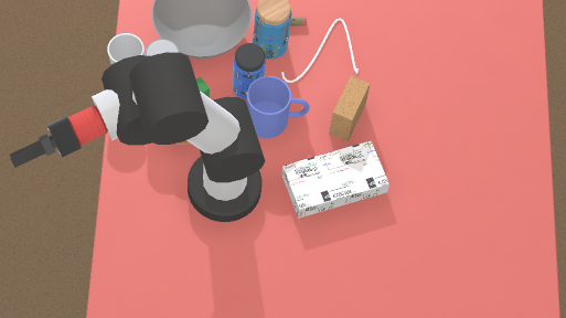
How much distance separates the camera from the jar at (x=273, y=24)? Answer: About 2.97m
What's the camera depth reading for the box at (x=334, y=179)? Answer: About 2.91m
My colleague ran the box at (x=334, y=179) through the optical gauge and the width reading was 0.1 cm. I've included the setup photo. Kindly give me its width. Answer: Roughly 0.1m. The 0.1 cm figure must have the wrong number or unit.
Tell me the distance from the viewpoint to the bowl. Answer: About 3.12m
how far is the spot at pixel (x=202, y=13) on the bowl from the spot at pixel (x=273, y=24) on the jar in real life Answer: About 0.21m
